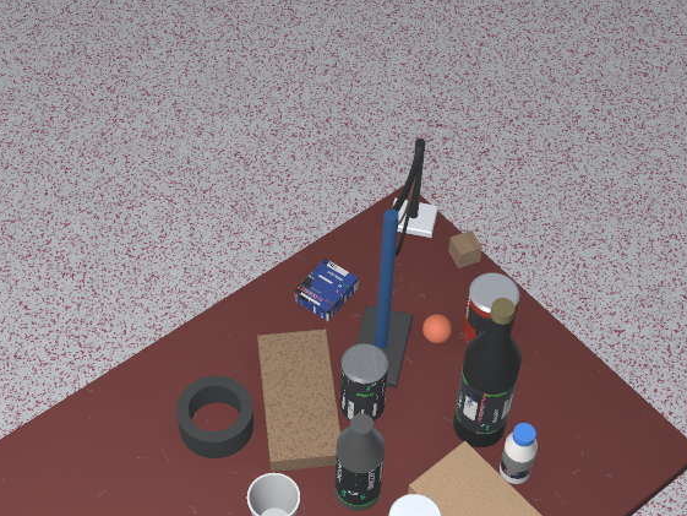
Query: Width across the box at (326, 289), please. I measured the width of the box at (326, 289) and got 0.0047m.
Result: 0.0047m can't be right. It looks like about 0.09m.
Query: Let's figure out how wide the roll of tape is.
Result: 0.11m
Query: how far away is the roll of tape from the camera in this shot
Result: 1.9m
